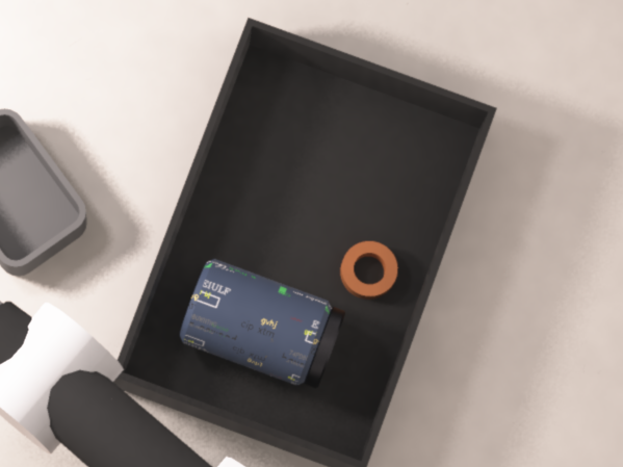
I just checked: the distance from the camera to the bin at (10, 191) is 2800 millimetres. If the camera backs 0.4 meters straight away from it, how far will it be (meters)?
3.2
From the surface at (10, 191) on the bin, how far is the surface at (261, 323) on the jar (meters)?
0.3
